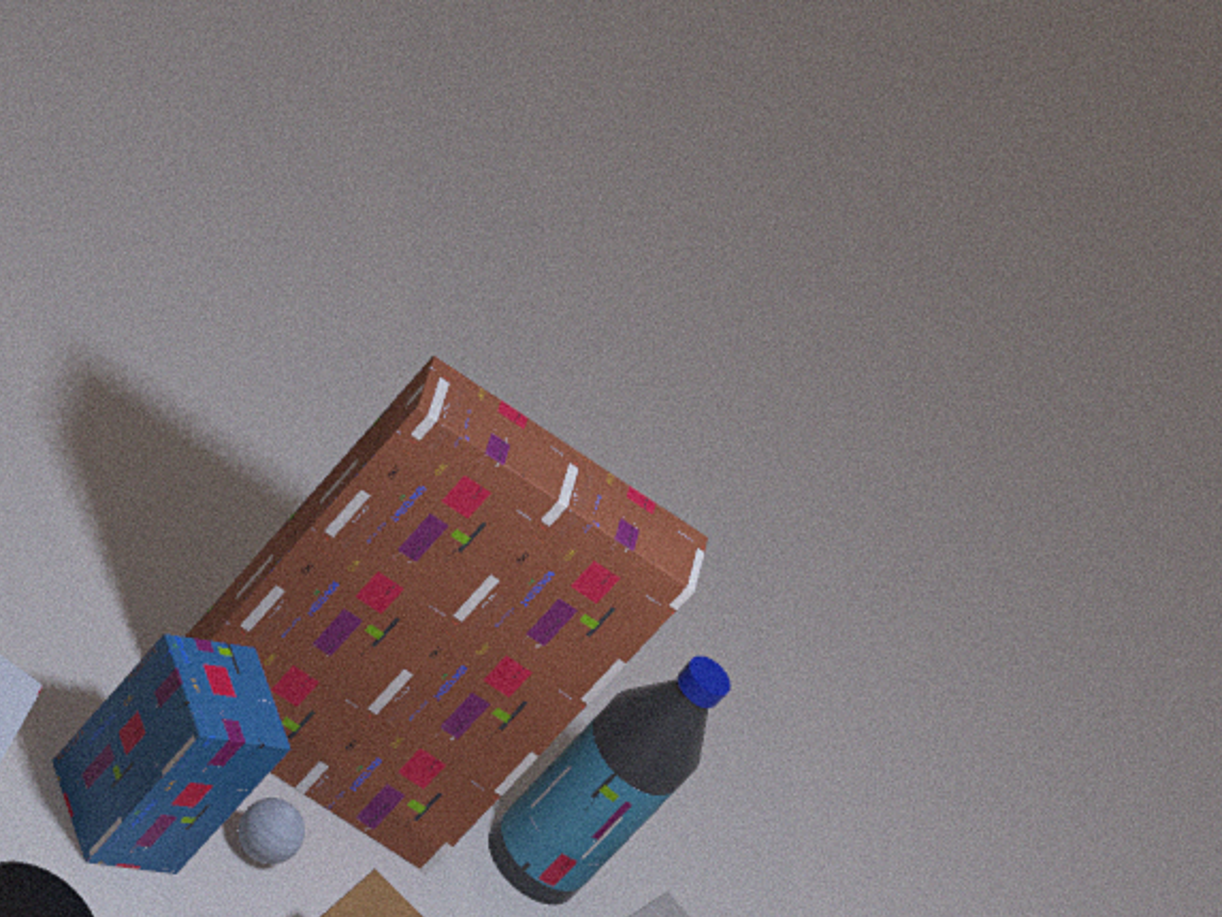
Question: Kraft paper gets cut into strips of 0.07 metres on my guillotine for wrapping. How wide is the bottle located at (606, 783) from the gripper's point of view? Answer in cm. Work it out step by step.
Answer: Distance ≈ 456.1 cm
Endpoints: (577, 739), (654, 812)
Apparent size = √((654 - 577)² + (812 - 739)²) = 106 px
Focal length ≈ 7560 px
True size = distance × apparent size / focal length = 456.1 × 106 / 7560 = 6.4 cm
